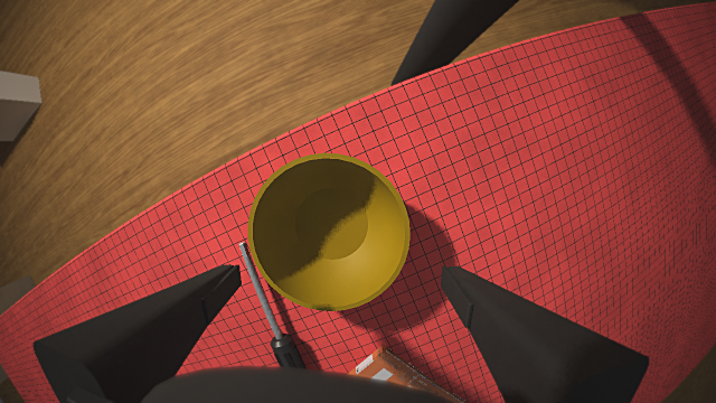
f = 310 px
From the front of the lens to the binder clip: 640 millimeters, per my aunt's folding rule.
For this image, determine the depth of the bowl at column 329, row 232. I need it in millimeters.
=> 210 mm
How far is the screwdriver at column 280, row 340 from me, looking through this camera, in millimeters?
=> 210 mm
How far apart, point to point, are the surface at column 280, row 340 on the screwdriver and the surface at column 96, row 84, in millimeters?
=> 1389 mm
